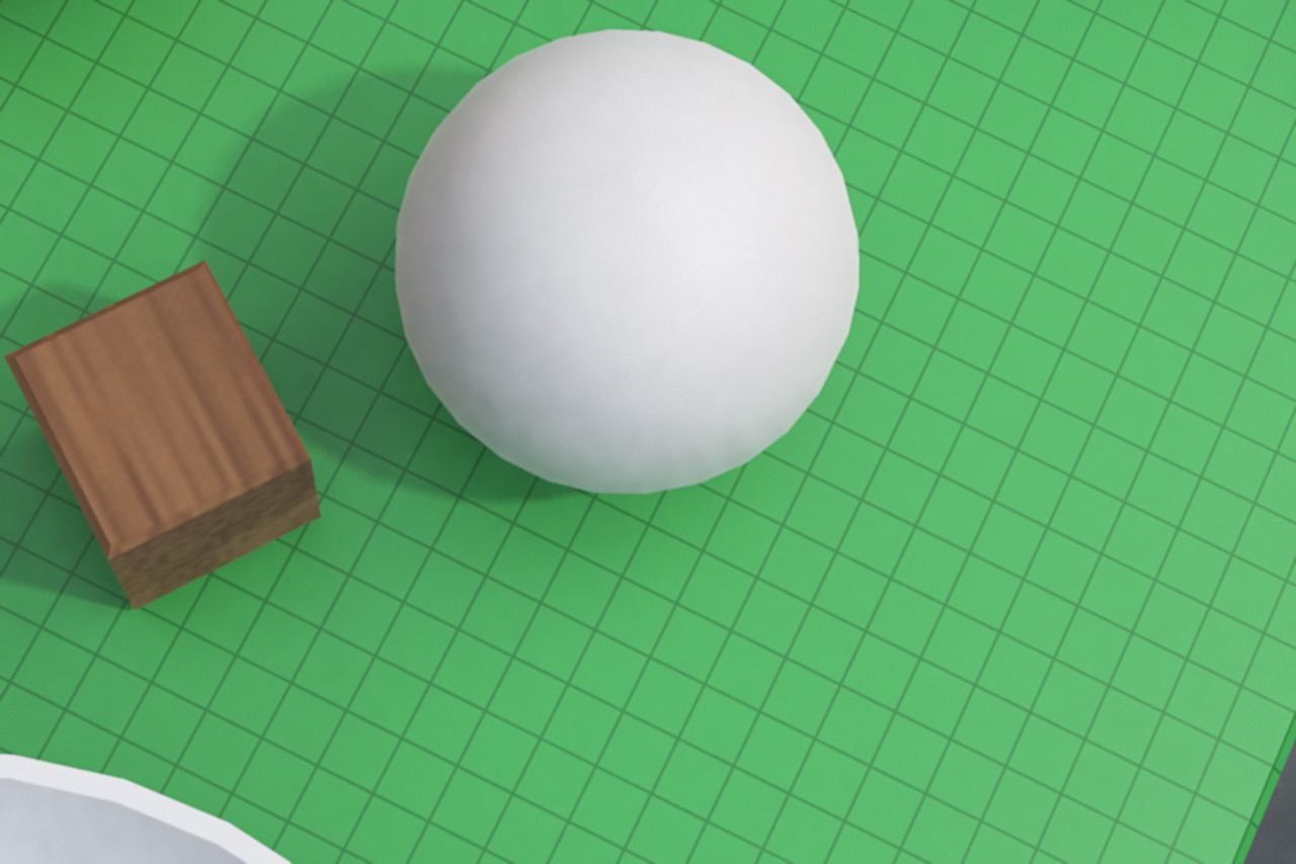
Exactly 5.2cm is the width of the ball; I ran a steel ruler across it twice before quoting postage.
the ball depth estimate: 28.5cm
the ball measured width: 5.2cm
